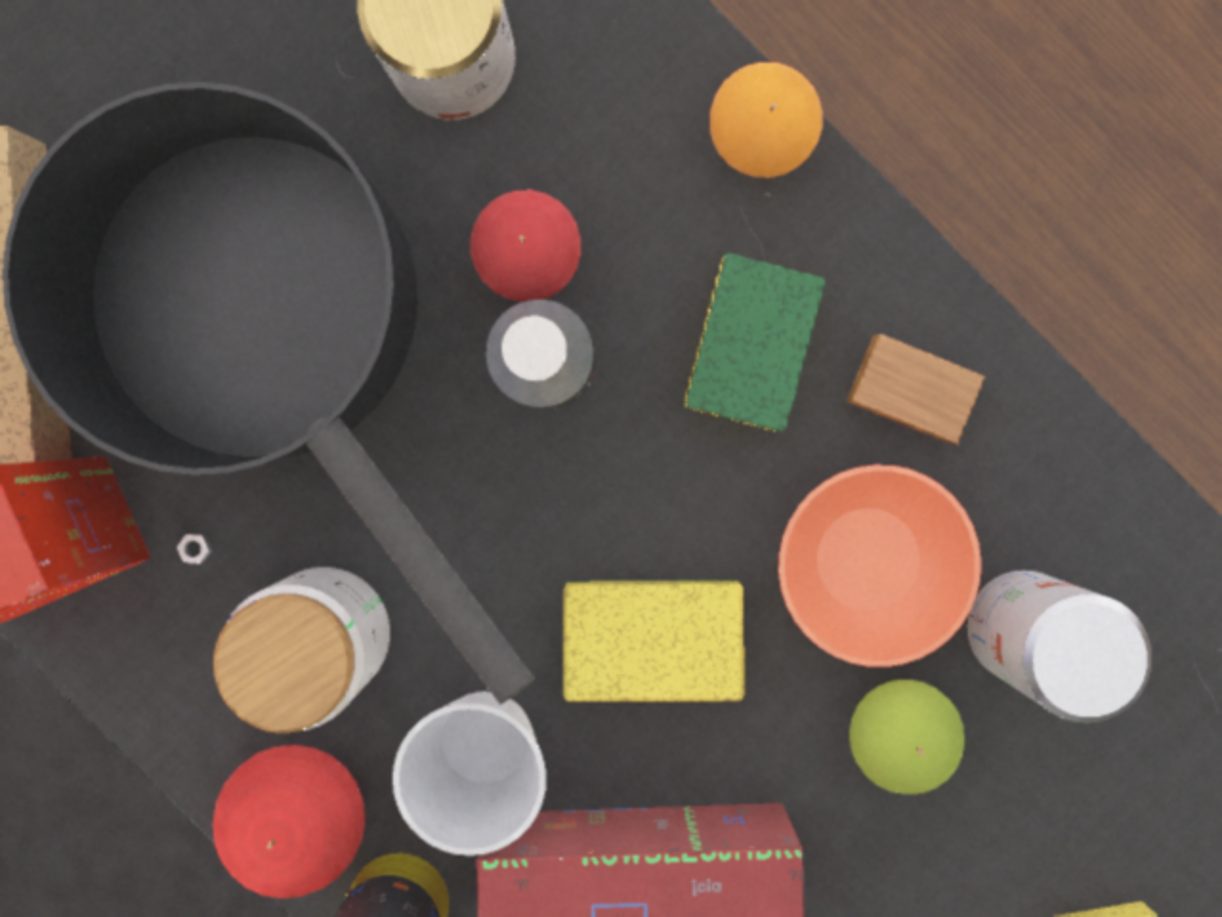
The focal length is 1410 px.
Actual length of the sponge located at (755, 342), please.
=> Maybe 91 millimeters.
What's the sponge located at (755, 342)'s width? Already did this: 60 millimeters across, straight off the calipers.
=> 60 millimeters, going by the figure you gave.
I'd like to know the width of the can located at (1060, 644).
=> 60 millimeters wide.
